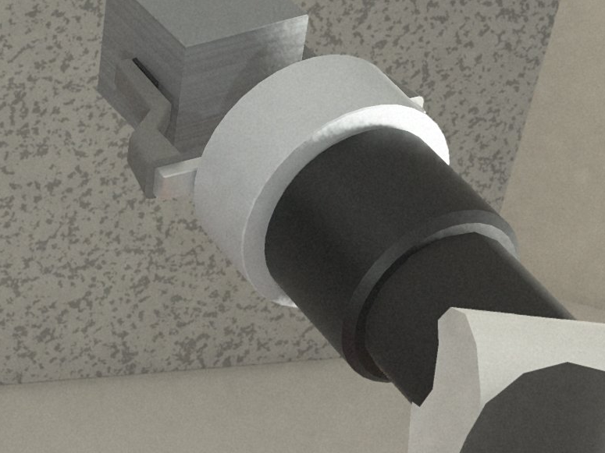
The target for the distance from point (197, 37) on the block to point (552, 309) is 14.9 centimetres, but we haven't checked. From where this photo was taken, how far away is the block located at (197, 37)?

It's about 83.6 centimetres away.

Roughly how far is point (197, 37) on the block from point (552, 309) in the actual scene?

They're about 17.3 centimetres apart.

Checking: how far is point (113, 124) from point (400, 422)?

Roughly 55.9 centimetres.

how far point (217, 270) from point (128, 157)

Roughly 216.6 centimetres.

